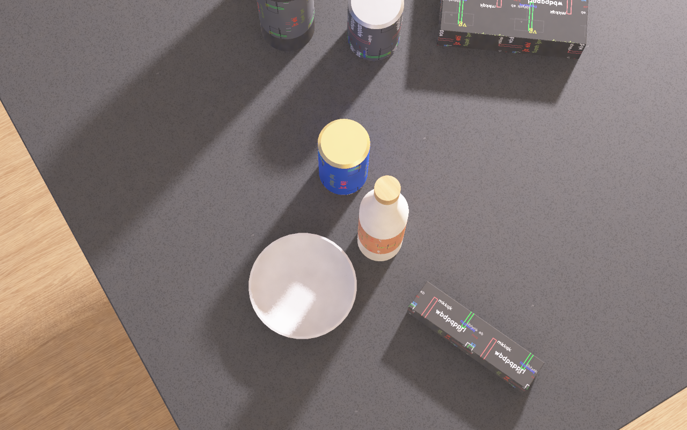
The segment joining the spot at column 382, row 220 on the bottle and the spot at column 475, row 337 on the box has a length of 0.21 m.
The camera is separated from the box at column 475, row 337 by 1.4 m.
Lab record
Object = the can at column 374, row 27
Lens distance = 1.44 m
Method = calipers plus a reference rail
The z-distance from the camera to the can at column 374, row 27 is 1.44 m.
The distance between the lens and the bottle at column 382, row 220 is 1.31 m.
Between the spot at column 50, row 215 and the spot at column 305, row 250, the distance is 1.15 m.
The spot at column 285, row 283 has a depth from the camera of 1.45 m.
